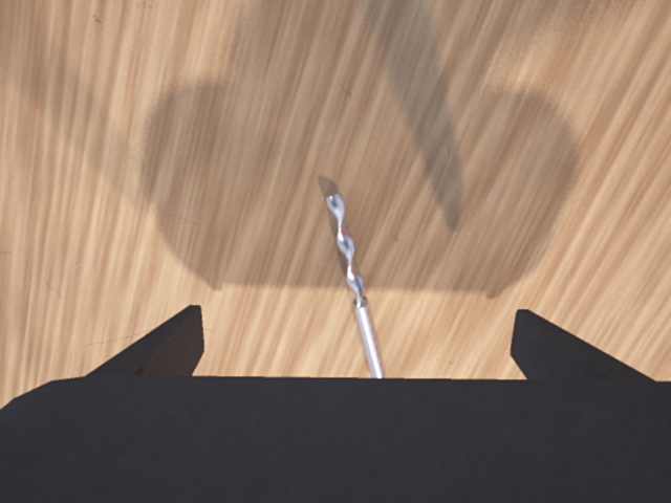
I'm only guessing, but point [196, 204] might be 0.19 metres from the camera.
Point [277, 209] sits 0.156 metres from the camera.
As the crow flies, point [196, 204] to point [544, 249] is 0.139 metres.
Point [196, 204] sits 0.156 metres from the camera.
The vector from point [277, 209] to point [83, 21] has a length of 0.093 metres.
